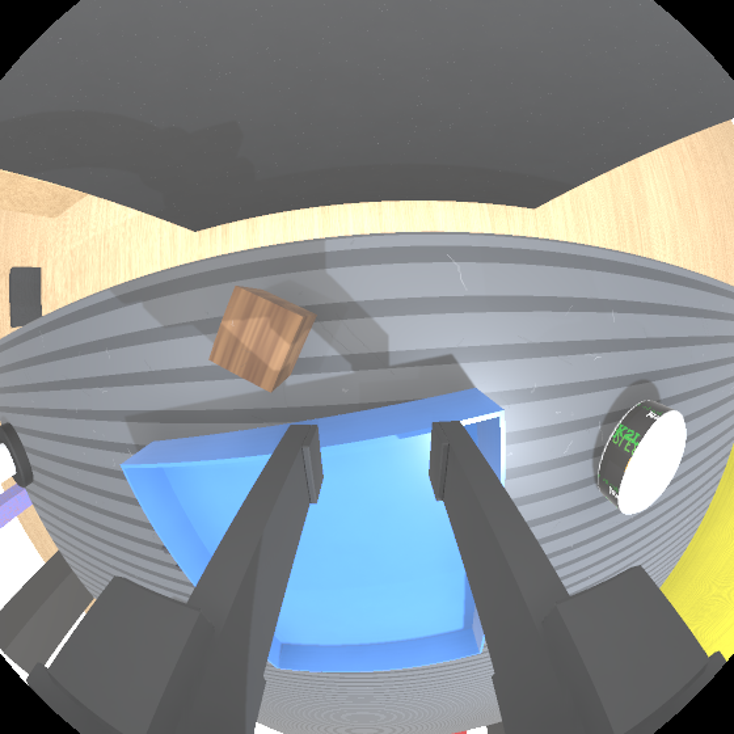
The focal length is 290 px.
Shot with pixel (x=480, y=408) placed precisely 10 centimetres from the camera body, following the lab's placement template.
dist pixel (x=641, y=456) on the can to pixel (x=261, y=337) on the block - 19.2 centimetres
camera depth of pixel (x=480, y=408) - 10 centimetres
